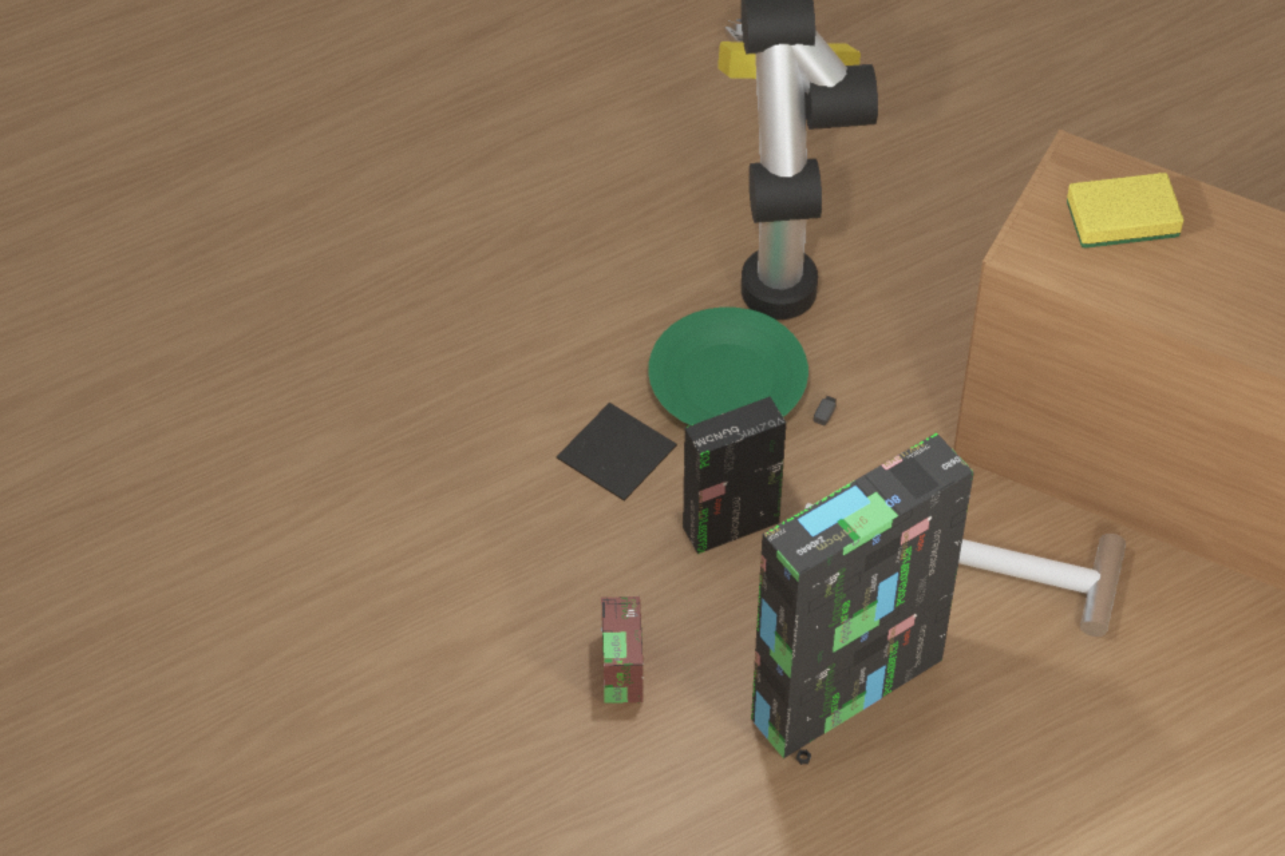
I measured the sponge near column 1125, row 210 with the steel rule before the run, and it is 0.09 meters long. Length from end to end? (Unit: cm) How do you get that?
True span ≈ 9.0 cm (as stated)
Answer: 9.0 cm
